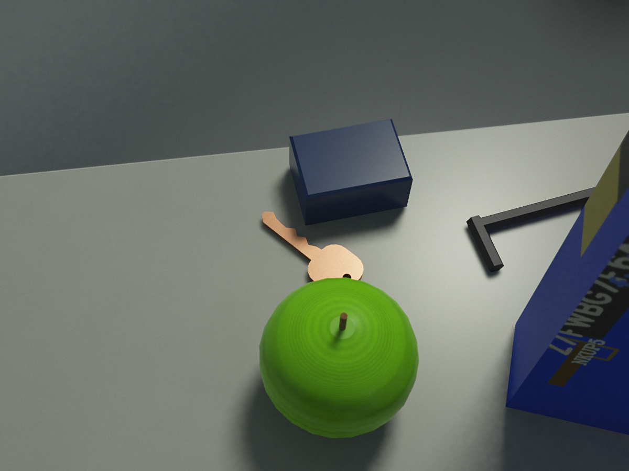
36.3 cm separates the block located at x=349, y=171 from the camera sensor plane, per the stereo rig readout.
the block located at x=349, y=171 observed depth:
36.3 cm
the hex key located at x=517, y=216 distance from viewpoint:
37.6 cm
